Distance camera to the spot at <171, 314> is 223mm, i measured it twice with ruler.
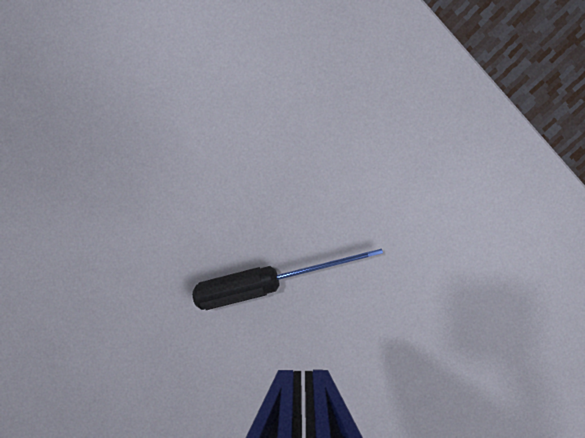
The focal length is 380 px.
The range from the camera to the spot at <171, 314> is 223mm.
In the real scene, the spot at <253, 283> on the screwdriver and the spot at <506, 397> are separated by 171mm, point to point.
